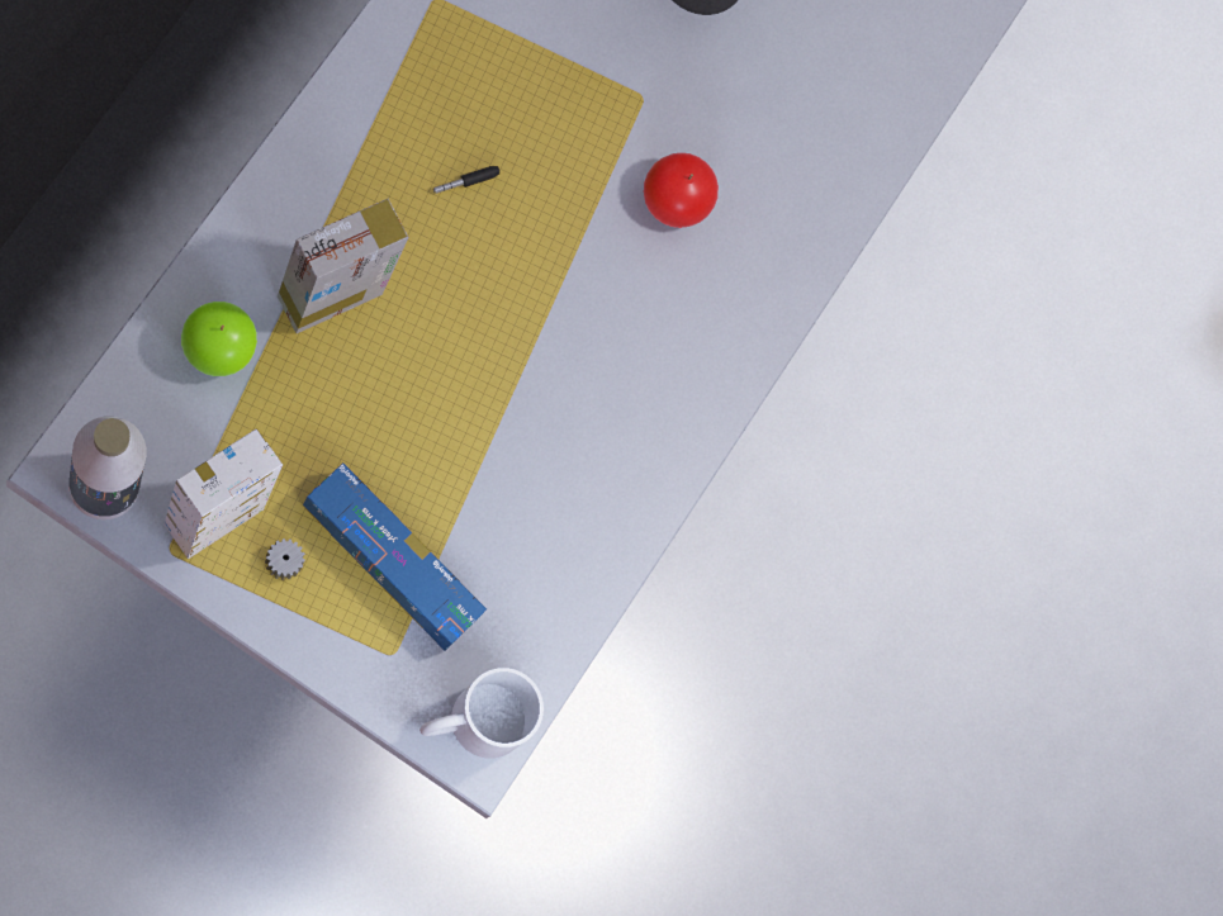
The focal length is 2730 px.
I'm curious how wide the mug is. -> Roughly 0.08 metres.
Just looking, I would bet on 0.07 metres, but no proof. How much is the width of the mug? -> Roughly 0.08 metres.
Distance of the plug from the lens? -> Roughly 2.57 metres.
